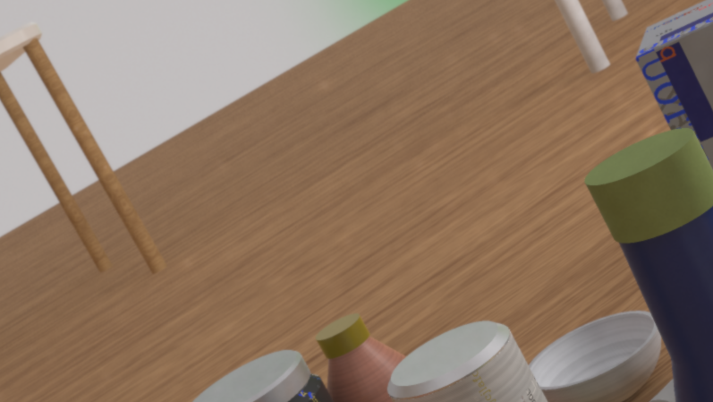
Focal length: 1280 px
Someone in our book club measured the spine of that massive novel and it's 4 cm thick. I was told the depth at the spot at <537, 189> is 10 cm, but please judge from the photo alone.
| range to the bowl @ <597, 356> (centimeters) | 83 |
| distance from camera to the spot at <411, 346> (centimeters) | 108 |
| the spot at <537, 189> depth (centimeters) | 136 |
